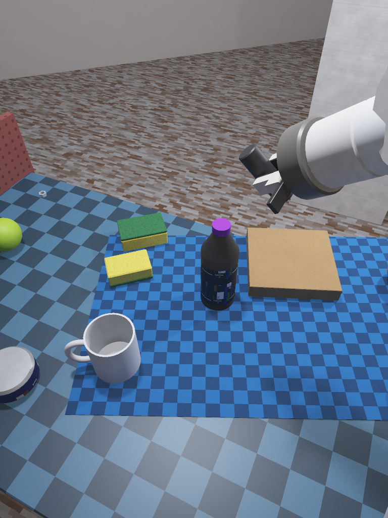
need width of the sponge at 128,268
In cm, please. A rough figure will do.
6
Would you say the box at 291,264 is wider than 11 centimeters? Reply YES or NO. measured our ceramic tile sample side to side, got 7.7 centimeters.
YES
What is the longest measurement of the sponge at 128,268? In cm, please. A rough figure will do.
8
